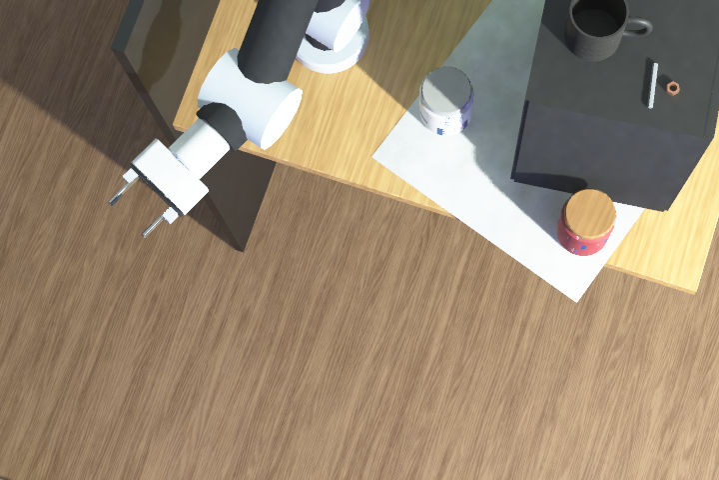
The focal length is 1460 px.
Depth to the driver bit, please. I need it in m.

1.98 metres.

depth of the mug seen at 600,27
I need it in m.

2.01 metres.

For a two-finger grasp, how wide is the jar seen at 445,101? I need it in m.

0.08 metres.

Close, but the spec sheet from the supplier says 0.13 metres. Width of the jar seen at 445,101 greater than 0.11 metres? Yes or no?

Yes.

